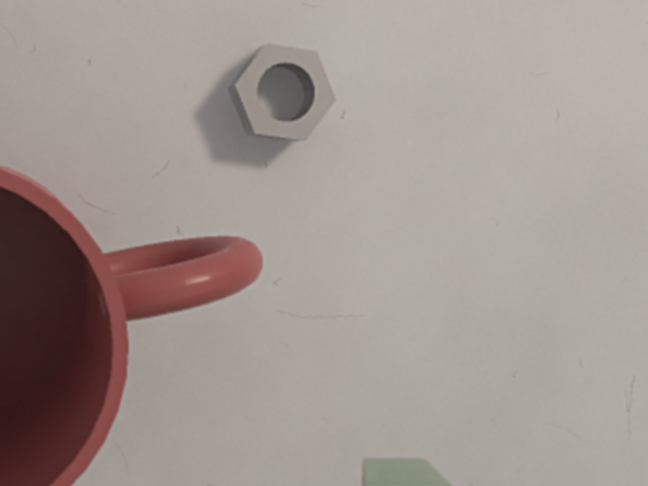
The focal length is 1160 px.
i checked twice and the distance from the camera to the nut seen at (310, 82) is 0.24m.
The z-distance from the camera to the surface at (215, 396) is 0.247m.
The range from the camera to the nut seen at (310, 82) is 0.24m.
